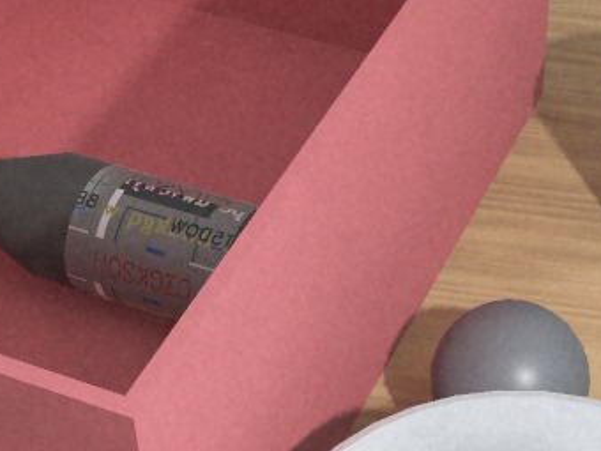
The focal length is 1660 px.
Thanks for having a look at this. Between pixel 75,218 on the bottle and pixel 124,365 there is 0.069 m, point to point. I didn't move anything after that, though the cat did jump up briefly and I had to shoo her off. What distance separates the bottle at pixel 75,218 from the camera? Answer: It's 0.738 m away.
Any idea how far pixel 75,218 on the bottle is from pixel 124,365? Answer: It's 0.069 m.
